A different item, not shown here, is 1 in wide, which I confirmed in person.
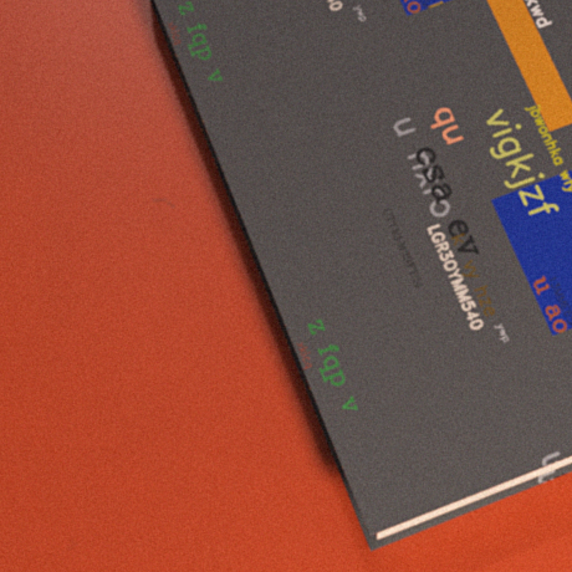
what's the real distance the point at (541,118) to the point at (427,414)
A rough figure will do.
approx 3 in

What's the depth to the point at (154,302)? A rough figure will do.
It's about 17 in away.

